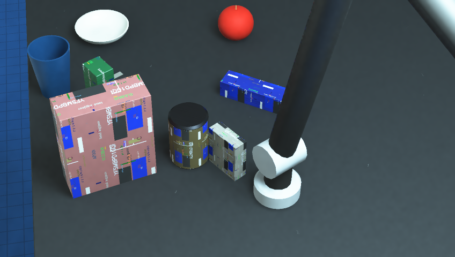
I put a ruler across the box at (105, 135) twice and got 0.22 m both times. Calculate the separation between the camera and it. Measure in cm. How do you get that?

Actual size ≈ 22.0 cm (your figure)
Endpoints: (59, 148), (152, 123)
Size in the image = √((152 - 59)² + (148 - 123)²) = 96 px
Focal length ≈ 840 px
Depth = focal length · actual size / size in the image = 840 · 22.0 / 96 = 192.5 cm
